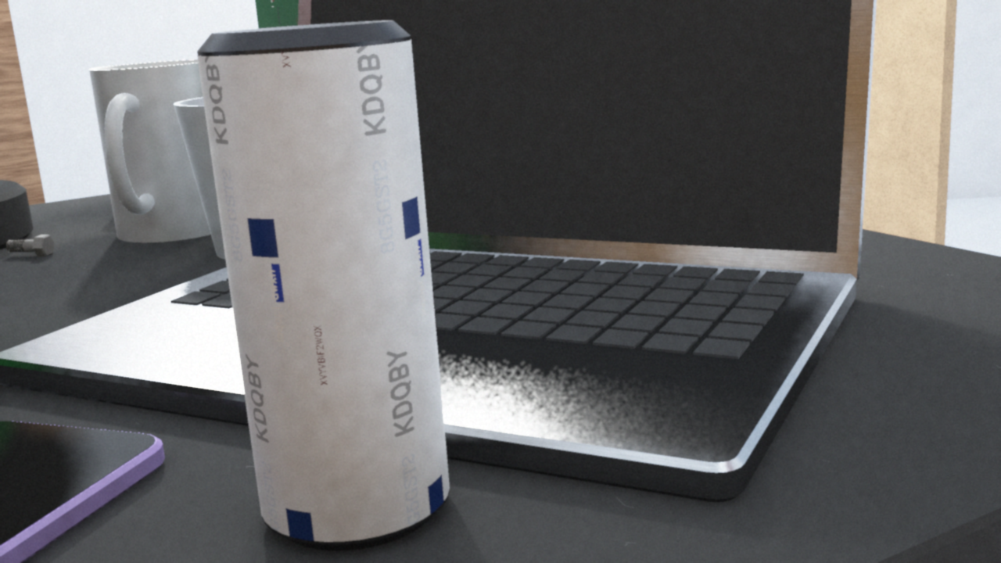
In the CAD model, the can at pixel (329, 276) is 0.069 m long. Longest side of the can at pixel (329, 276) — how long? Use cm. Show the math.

Real size ~ 6.9 cm (given)
So the length is 6.9 cm.
